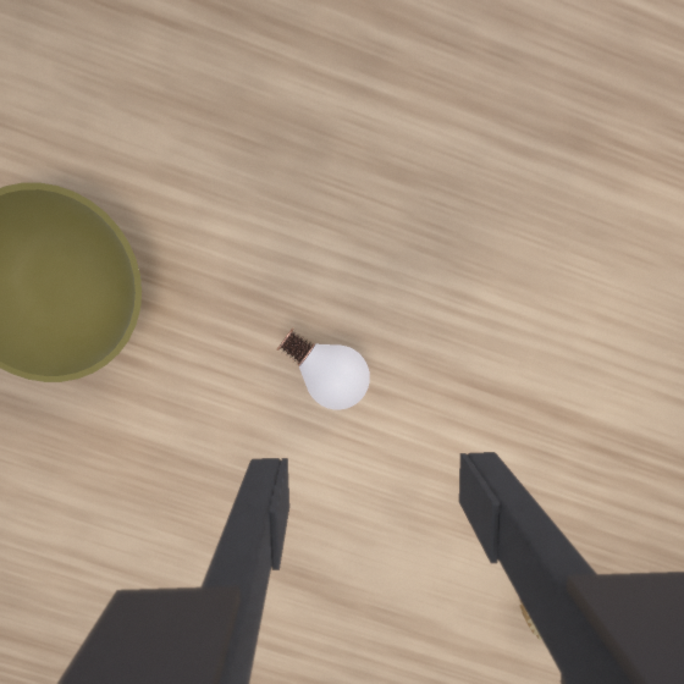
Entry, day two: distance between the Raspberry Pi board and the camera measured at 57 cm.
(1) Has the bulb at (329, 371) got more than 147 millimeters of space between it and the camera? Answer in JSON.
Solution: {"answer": true}
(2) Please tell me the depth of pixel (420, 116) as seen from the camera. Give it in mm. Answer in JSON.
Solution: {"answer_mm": 236}
